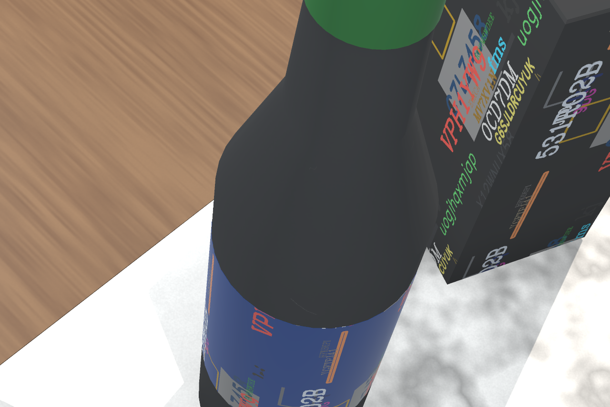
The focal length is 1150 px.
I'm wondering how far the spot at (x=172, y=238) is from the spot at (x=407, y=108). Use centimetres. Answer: 21 cm
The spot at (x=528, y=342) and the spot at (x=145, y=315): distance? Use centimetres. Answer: 14.7 cm
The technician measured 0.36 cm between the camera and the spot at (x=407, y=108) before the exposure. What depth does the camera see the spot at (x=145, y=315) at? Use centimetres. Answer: 43.3 cm
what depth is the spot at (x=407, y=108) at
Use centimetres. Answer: About 26 cm, going by the photo. Is 0.36 cm a typo?
